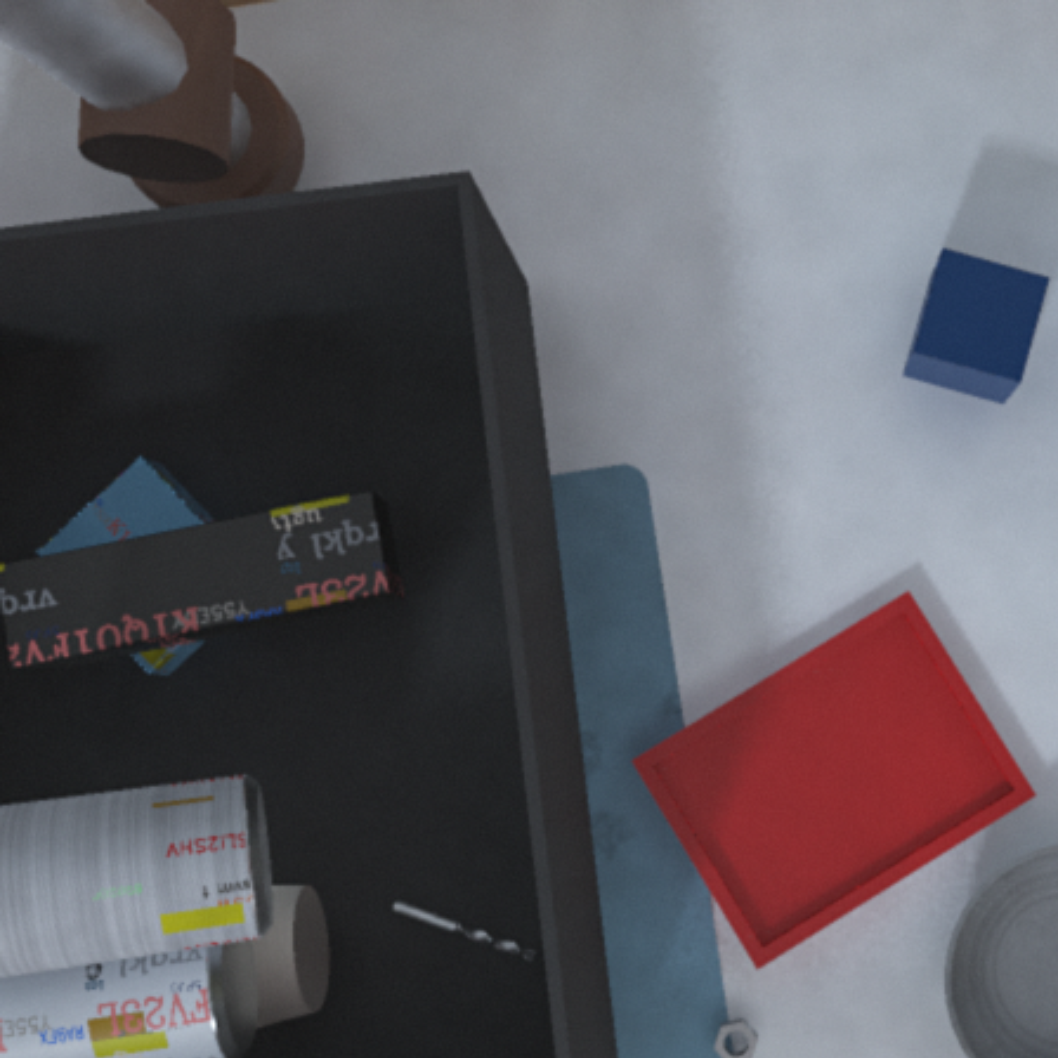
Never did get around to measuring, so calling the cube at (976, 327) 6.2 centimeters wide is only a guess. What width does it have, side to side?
Roughly 5.5 centimeters.
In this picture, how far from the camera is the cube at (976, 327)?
Roughly 75.9 centimeters.
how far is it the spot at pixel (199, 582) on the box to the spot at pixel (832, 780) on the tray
Roughly 31.8 centimeters.
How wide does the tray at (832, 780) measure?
Roughly 16.1 centimeters.
